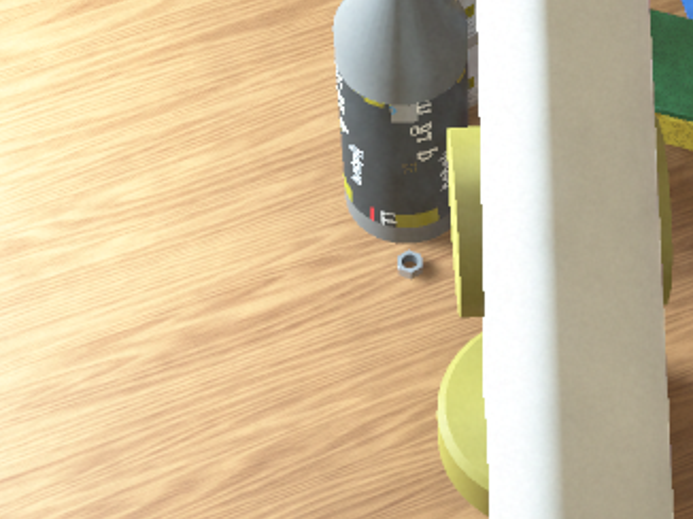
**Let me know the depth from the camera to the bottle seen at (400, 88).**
~1327 mm

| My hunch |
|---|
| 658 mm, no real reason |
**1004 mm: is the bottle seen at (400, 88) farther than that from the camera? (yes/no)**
Yes

